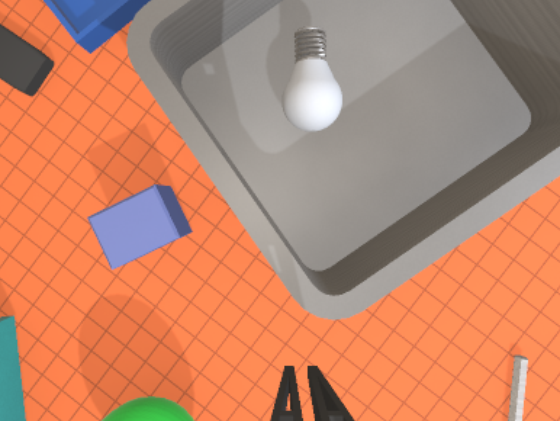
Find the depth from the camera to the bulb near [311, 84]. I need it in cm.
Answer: around 13.8cm
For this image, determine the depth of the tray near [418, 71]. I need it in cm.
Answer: around 16cm
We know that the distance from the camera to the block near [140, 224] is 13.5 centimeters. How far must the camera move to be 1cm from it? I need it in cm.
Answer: 12.5cm
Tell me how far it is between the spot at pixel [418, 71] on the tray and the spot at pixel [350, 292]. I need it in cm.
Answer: around 9.2cm
